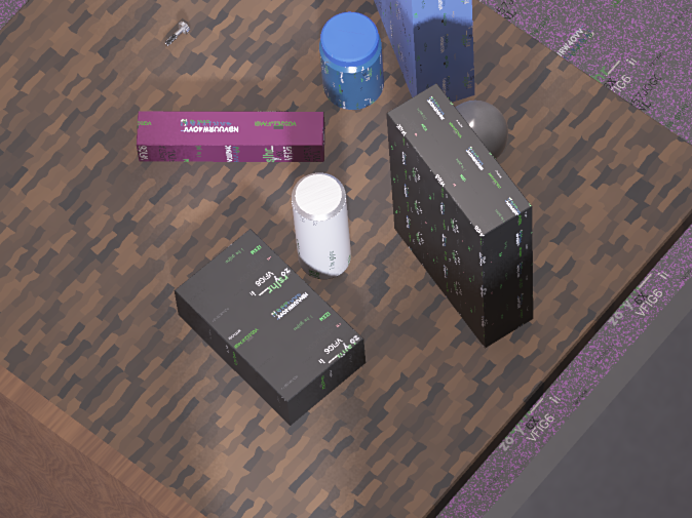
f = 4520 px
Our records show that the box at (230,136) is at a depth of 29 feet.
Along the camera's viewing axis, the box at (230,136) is 29 feet out.
